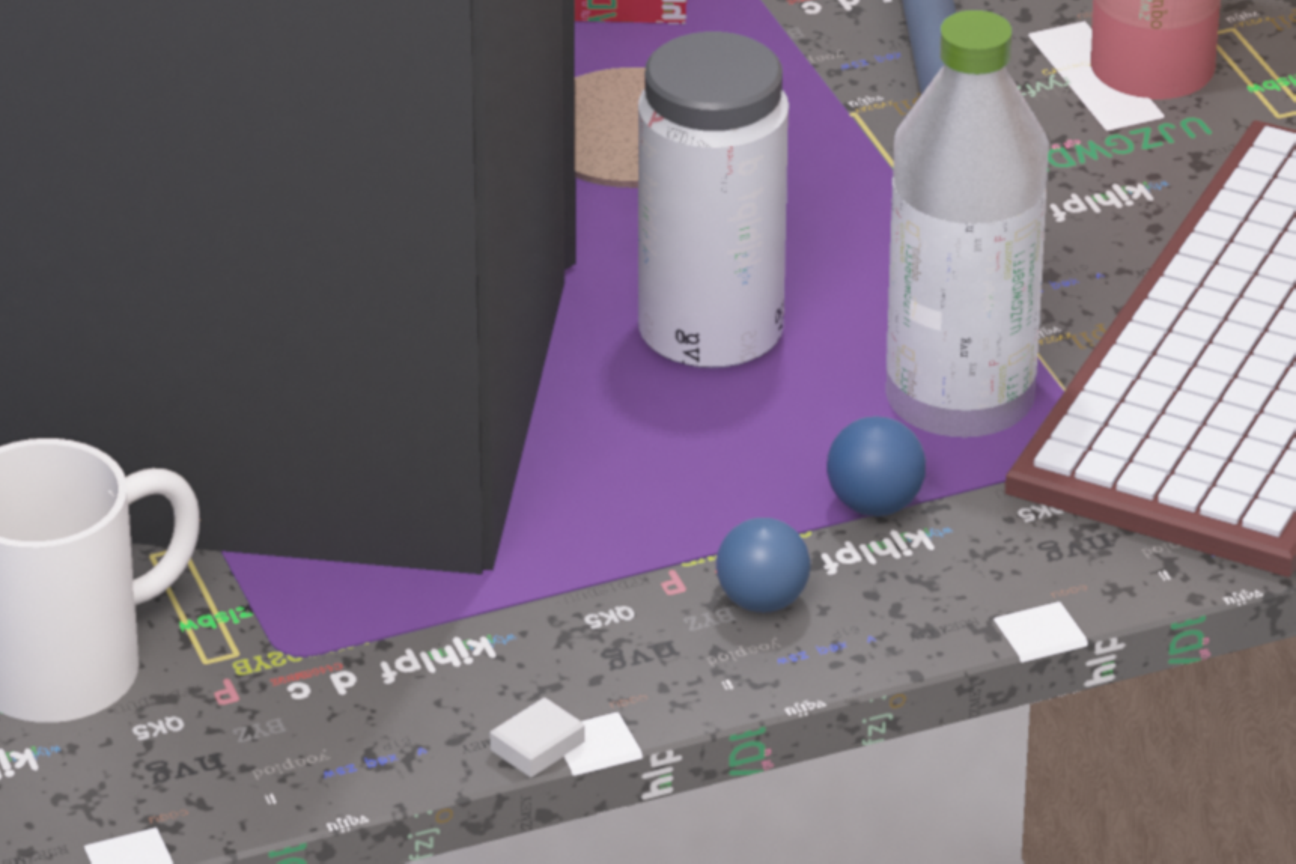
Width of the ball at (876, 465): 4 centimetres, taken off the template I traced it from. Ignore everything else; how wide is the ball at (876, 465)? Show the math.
Real size = 4.0 cm (your figure)
No estimate is needed, so the answer is 4.0 cm.
